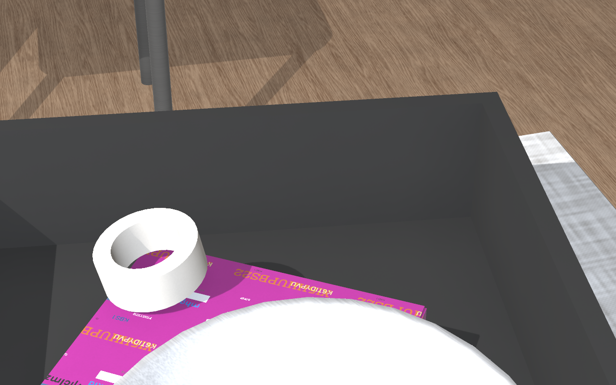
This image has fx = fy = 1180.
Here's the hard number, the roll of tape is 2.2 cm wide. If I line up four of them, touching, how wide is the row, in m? It works out to 0.088 meters.
